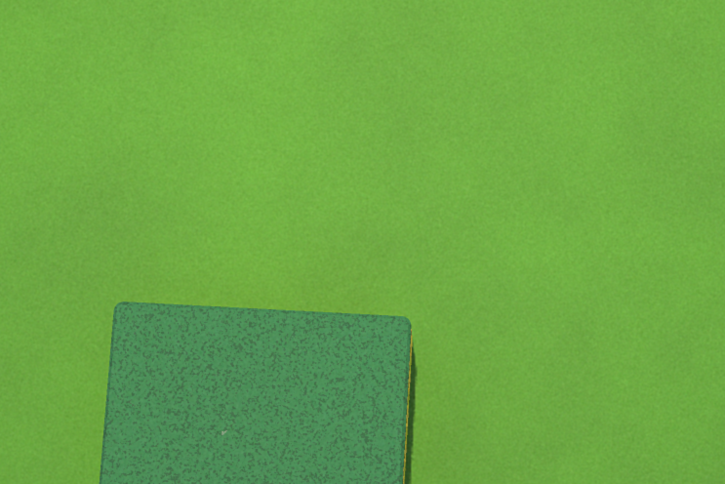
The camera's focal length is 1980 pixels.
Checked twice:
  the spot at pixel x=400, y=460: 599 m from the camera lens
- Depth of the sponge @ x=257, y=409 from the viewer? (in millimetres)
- Roughly 603 mm from the viewpoint.
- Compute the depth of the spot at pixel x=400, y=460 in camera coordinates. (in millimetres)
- About 599 mm, going by the photo. Is 599 m a typo?
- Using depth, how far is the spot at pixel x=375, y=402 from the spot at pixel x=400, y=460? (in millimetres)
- Approximately 19 mm.
